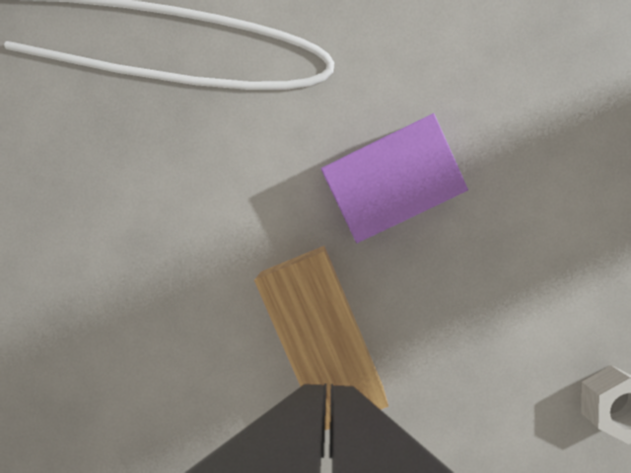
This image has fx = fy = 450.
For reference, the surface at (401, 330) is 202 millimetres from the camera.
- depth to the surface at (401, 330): 202 millimetres
